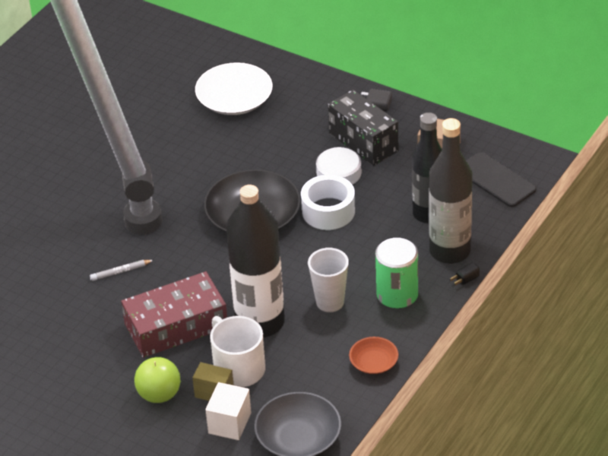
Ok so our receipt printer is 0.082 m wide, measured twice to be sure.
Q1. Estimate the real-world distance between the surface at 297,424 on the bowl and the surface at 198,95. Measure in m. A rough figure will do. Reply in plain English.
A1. My estimate is 0.9 m.

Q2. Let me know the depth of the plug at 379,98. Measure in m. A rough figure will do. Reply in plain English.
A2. Looks like 3.9 m.

